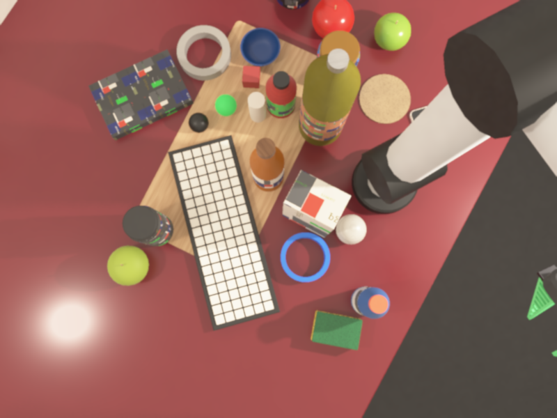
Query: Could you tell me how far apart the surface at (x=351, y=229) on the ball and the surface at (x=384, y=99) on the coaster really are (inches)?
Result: 11.2 inches.
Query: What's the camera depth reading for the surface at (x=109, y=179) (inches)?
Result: 40 inches.
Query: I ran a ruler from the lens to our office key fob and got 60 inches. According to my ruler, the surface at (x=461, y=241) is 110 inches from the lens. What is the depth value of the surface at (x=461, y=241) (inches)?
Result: 110 inches.
